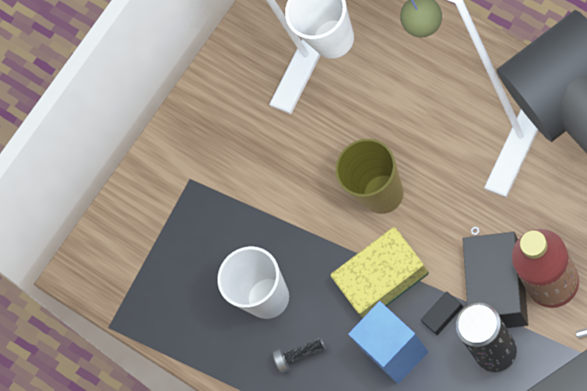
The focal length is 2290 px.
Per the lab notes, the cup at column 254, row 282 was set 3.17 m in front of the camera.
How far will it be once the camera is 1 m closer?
2.17 m
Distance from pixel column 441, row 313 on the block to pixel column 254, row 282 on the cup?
approximately 0.27 m
